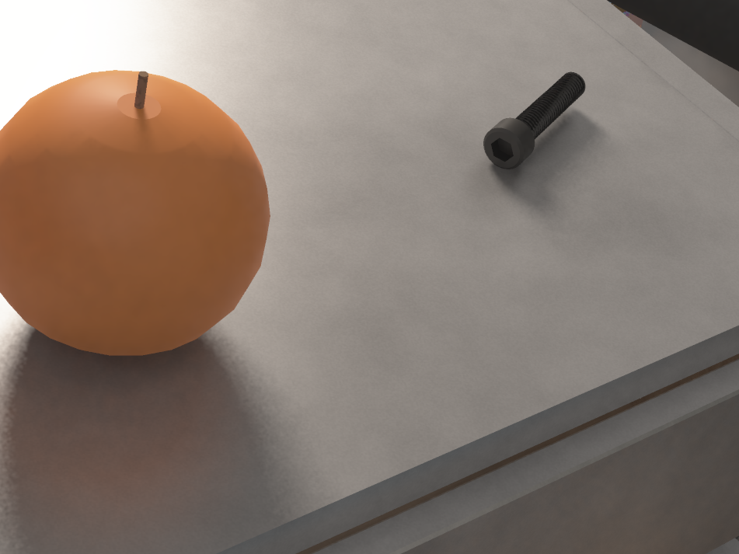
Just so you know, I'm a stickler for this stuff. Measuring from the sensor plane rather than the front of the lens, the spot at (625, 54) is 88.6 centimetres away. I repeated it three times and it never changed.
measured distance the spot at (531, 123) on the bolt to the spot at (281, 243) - 14.8 centimetres
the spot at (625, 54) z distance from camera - 88.6 centimetres
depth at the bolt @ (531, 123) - 79.1 centimetres
